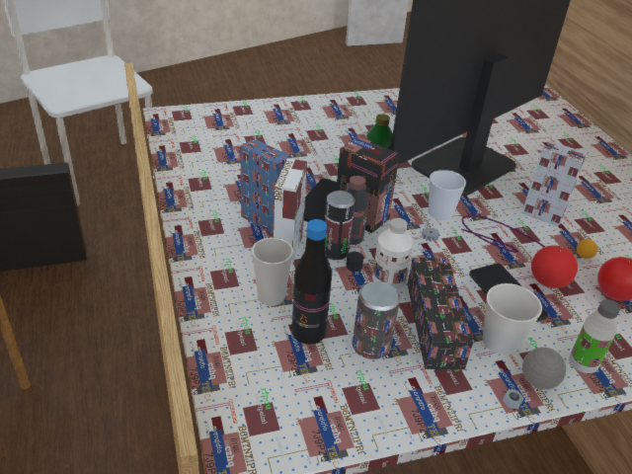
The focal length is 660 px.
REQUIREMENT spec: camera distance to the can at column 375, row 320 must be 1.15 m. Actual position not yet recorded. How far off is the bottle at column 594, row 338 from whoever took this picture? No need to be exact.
1.05 m
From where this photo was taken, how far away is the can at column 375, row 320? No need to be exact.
1.03 m
